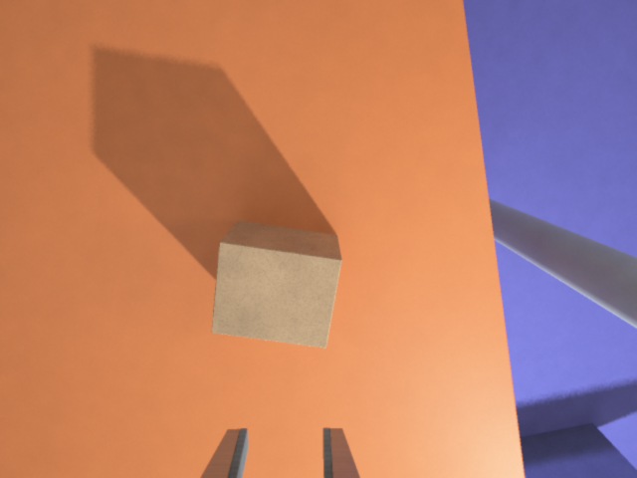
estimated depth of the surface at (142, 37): 0.41m.
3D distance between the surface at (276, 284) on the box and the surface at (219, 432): 0.28m.
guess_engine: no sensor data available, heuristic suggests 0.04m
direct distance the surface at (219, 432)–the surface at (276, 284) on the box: 0.28m.
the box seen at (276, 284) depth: 0.38m.
